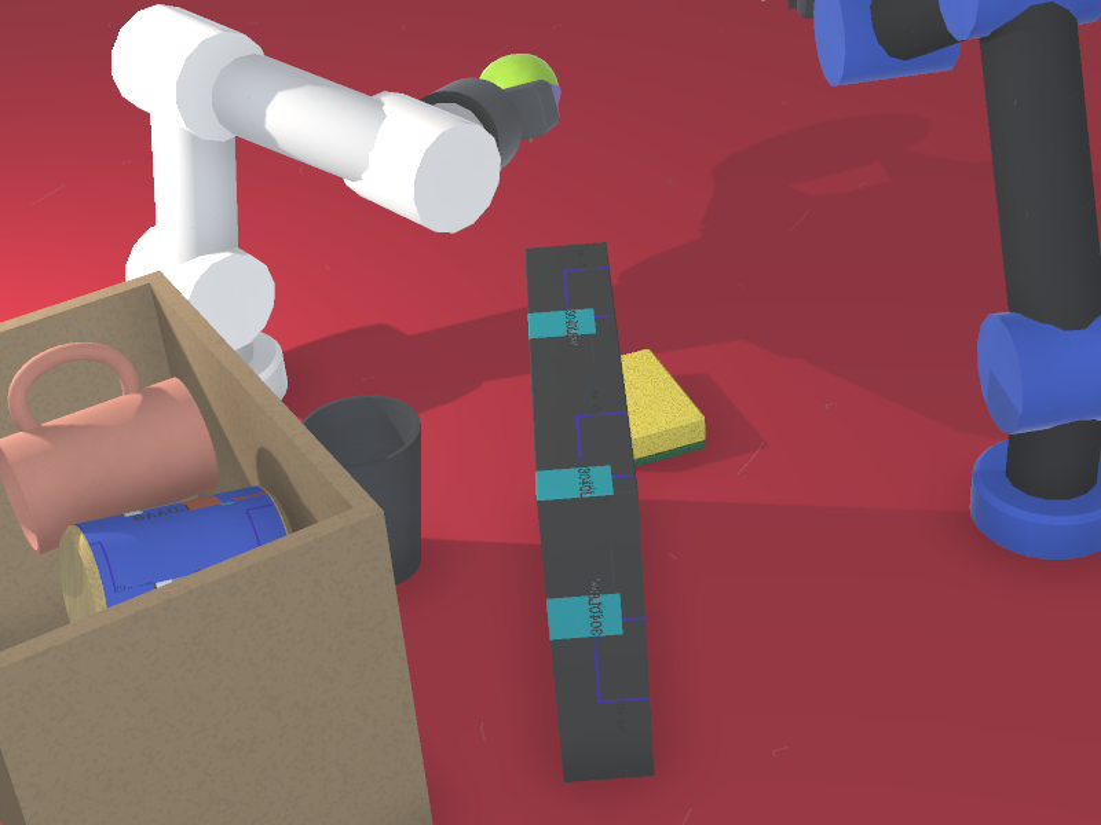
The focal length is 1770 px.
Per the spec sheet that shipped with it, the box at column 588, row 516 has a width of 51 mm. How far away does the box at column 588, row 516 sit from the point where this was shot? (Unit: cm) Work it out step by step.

True size ≈ 5.1 cm (given)
Endpoints: (539, 515), (639, 508)
Apparent size = sqrt((639 - 539)^2 + (515 - 508)^2) = 100 px
Depth = focal length * true size / apparent size = 1770 * 5.1 / 100 = 90.3 cm
